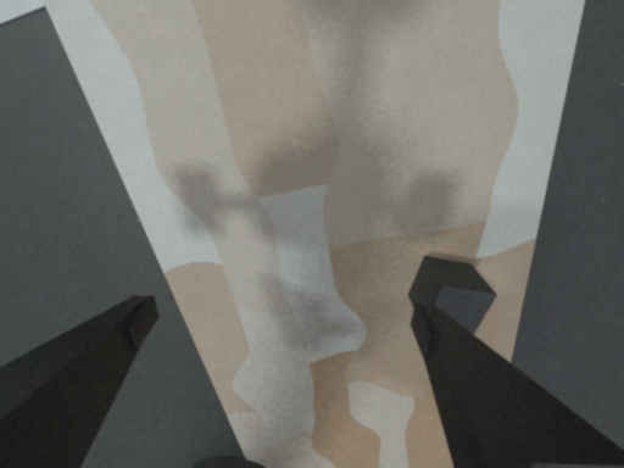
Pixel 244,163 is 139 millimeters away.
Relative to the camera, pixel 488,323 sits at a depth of 182 millimeters.
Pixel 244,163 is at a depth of 139 millimeters.
